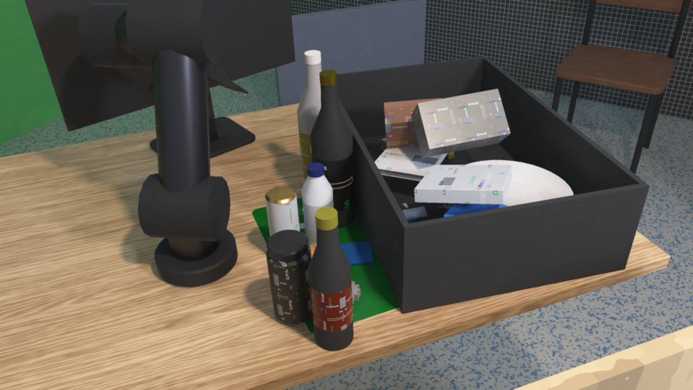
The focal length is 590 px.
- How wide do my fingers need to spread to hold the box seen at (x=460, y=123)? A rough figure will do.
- 0.1 meters
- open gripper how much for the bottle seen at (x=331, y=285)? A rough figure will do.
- 0.06 meters
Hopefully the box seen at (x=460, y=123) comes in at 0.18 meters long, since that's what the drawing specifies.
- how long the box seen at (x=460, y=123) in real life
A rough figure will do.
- 0.17 meters
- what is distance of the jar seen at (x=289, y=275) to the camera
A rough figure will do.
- 0.86 meters
